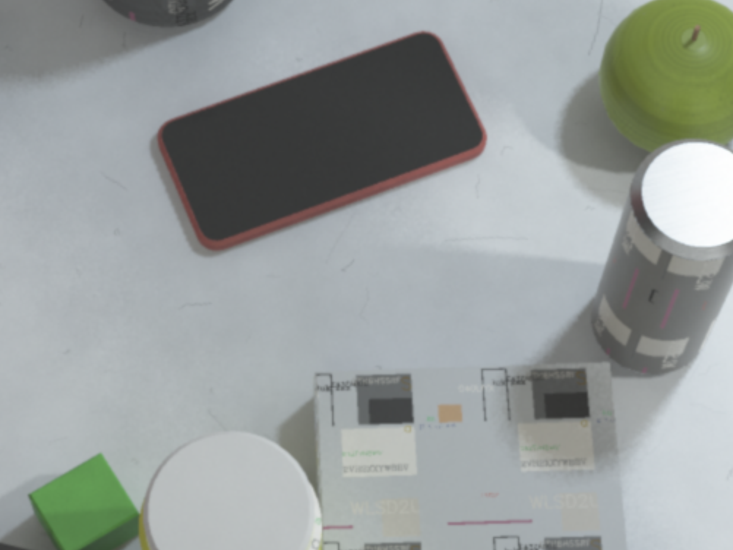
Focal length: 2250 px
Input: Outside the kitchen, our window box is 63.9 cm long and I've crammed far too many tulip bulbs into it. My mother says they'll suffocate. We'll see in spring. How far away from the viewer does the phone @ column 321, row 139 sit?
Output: About 104.1 cm from the camera.
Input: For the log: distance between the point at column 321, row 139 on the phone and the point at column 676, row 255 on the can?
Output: 21.5 cm or so.
